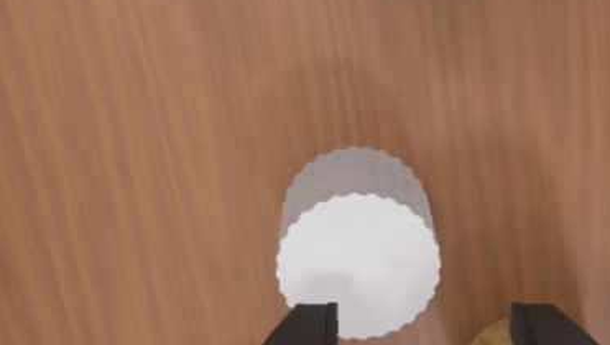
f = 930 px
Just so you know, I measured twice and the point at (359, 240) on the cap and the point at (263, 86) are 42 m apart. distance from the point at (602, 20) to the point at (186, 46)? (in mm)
Roughly 91 millimetres.
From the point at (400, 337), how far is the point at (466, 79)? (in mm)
Roughly 68 millimetres.
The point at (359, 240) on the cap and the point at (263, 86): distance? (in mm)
42 m can't be right. It looks like about 42 millimetres.
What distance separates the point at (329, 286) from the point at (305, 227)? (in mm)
Roughly 15 millimetres.
